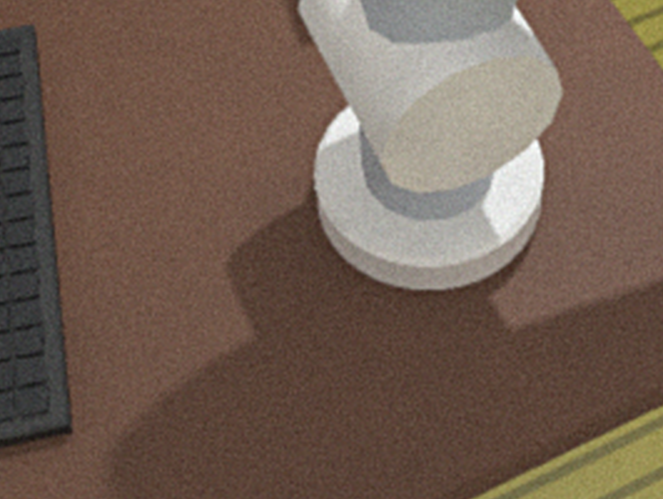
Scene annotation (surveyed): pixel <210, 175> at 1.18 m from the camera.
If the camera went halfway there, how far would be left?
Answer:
0.59 m
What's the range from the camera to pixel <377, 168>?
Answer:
1.07 m
